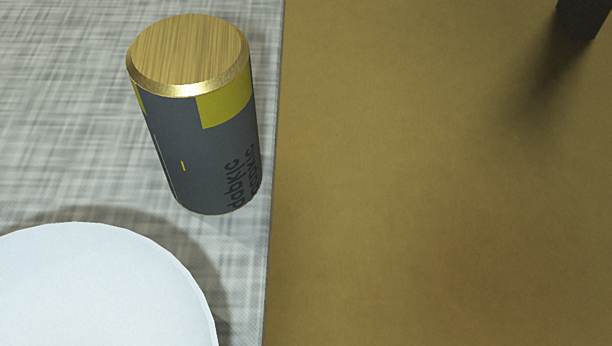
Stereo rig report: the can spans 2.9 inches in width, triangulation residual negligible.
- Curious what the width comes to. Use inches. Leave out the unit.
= 2.9
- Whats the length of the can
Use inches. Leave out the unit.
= 6
